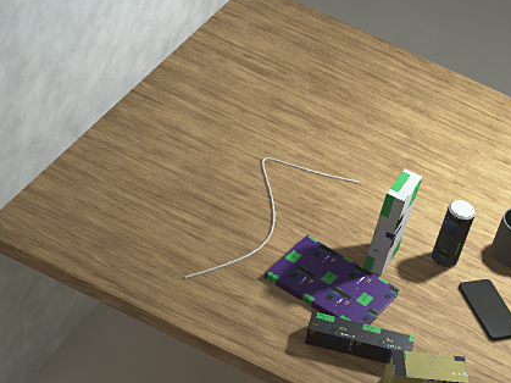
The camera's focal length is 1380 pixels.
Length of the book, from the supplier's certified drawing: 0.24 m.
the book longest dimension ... 0.24 m
